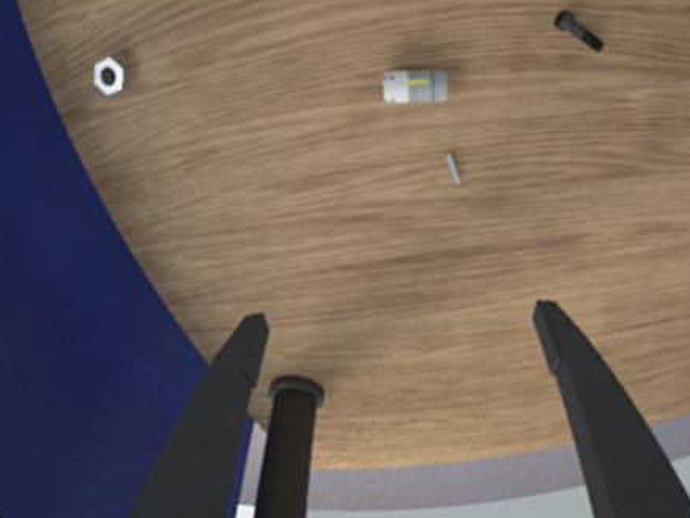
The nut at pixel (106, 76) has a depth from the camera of 321 millimetres.
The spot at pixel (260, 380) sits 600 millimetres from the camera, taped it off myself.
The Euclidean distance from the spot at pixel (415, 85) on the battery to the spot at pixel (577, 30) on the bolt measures 137 millimetres.
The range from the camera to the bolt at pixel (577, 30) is 242 millimetres.
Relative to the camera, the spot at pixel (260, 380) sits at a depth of 600 millimetres.
